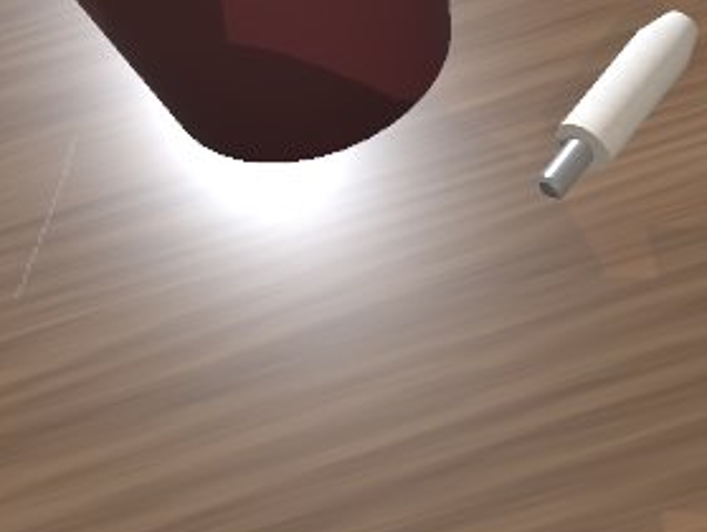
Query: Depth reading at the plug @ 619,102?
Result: 20.3 cm
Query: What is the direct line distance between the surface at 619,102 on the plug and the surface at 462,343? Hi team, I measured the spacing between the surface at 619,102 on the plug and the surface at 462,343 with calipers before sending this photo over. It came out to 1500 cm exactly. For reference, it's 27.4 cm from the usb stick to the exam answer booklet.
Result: I think there's been a mix-up: it looks like 5.1 cm, not 1500 cm.
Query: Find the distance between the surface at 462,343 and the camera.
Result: 19.5 cm
